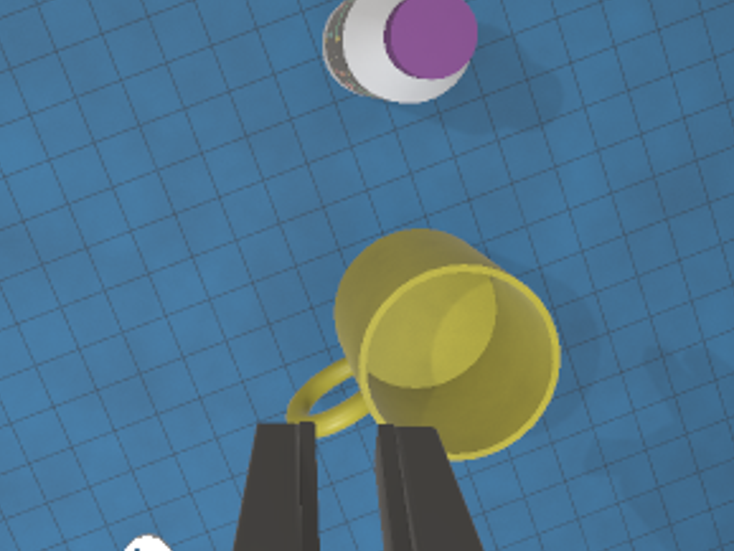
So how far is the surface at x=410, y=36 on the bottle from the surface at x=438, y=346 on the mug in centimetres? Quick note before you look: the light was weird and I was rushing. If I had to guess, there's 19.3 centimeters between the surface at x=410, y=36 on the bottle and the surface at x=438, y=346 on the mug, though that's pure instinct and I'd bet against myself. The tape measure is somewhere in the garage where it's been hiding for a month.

Around 19.4cm.

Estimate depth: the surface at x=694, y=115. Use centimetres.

It's about 44.3cm away.

